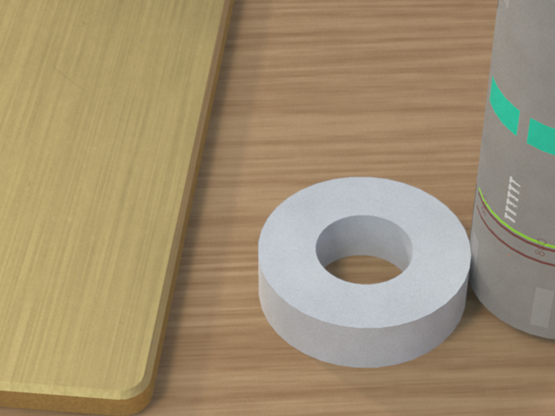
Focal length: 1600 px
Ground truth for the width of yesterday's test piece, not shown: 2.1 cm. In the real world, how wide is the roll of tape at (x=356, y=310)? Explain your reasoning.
Depth ≈ 51.5 cm
Endpoints: (258, 272), (468, 272)
Apparent span = 468 − 258 = 210 px
Physical span = depth × apparent span ÷ focal length = 51.5 × 210 ÷ 1600 = 6.8 cm
